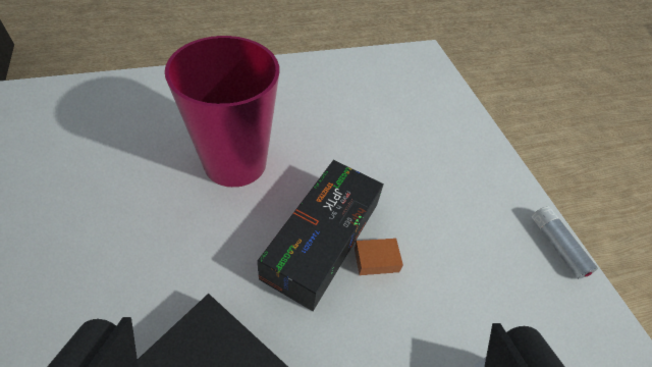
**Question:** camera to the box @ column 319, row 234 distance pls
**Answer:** 325 mm.

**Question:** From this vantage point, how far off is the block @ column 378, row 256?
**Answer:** 342 mm.

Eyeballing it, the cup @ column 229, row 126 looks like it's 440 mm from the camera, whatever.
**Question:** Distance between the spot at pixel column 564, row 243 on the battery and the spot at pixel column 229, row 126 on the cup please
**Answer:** 296 mm.

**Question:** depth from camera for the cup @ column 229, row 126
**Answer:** 313 mm.

